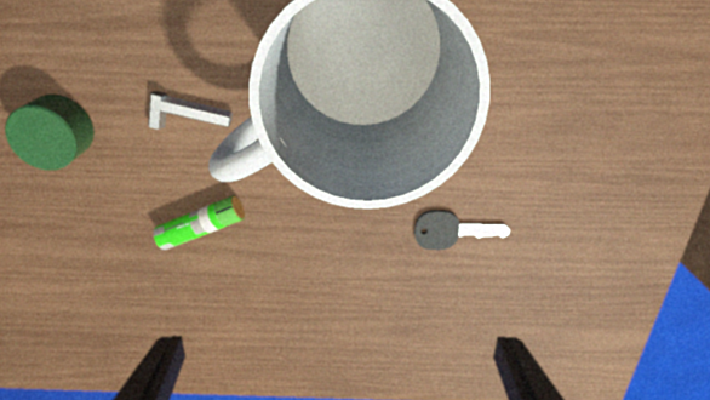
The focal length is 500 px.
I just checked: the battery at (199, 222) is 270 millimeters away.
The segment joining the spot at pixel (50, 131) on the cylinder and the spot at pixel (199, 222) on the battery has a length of 84 millimeters.
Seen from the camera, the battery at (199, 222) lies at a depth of 270 millimeters.
